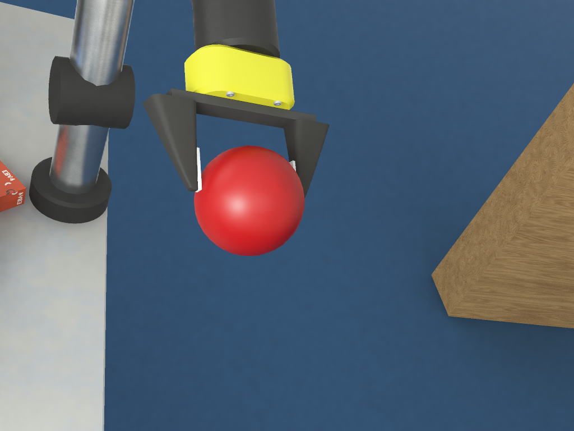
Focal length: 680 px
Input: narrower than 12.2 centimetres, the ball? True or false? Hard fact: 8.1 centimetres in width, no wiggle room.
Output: True
